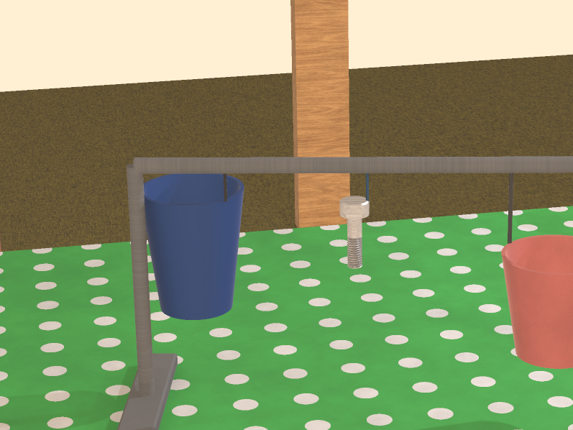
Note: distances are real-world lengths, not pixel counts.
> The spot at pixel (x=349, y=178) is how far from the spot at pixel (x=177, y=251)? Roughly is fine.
About 3.1 m.
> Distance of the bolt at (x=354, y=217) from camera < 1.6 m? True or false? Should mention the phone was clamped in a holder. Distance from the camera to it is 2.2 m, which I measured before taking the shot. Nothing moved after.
False.
